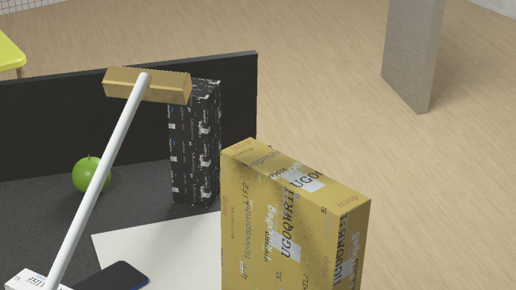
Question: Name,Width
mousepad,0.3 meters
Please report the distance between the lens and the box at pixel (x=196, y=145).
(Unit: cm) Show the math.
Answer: Physical size ≈ 8.9 cm
Edges: (170, 142), (221, 142)
Size in pixels = 221 − 170 = 51 px
Focal length ≈ 800 px
Depth = focal length × physical size / size in pixels = 800 × 8.9 / 51 = 139.6 cm
